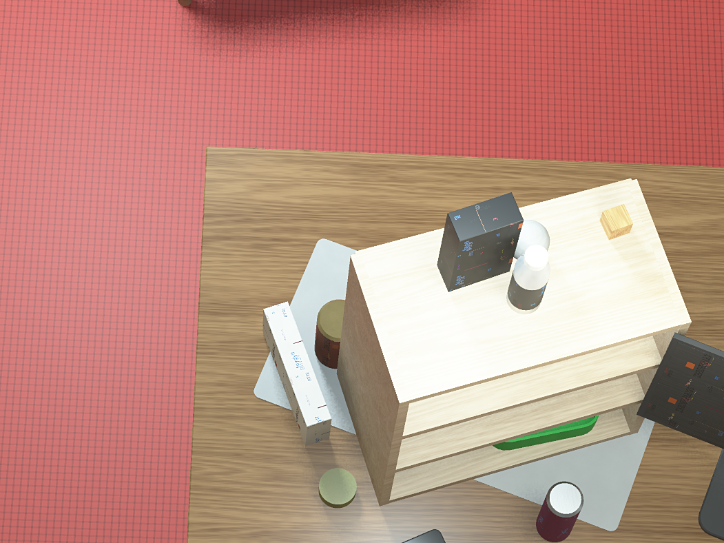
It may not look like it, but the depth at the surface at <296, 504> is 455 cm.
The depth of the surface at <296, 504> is 455 cm.
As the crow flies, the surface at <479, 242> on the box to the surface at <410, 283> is 21 cm.
